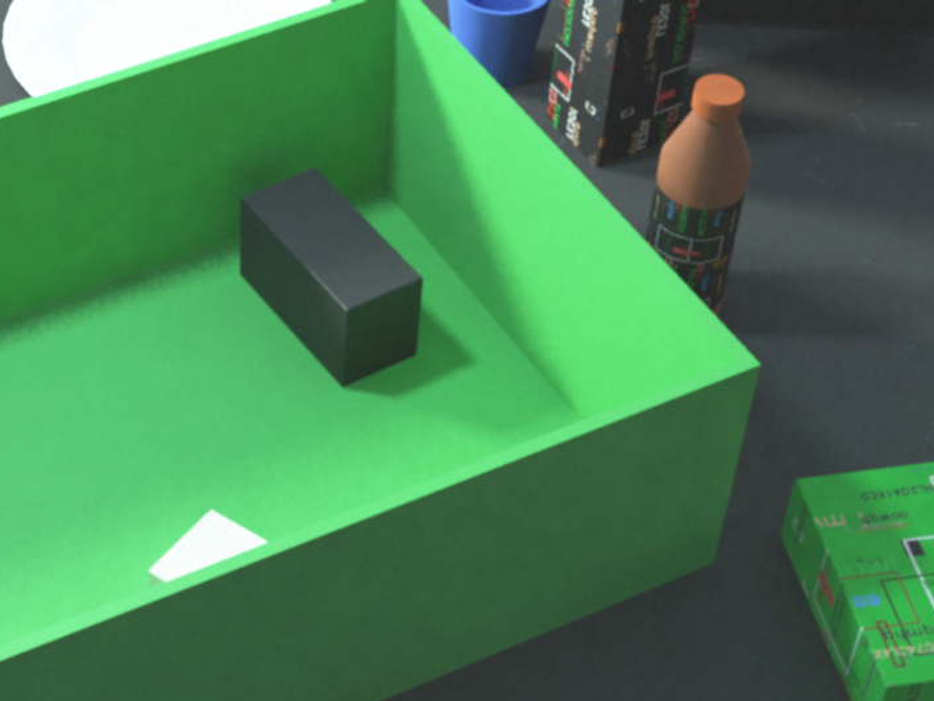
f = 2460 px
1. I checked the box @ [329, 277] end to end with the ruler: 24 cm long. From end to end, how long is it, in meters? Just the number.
0.24
